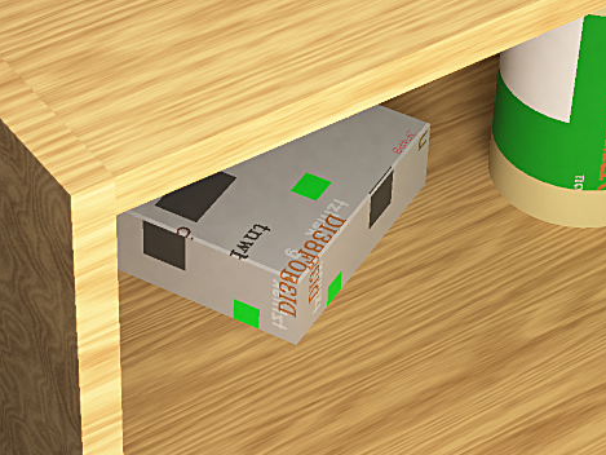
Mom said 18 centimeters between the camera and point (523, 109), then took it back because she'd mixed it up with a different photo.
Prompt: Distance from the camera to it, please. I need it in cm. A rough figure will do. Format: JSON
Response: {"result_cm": 66}

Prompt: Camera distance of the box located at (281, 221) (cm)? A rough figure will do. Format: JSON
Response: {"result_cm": 64}

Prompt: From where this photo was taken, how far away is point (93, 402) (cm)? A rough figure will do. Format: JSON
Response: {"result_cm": 42}

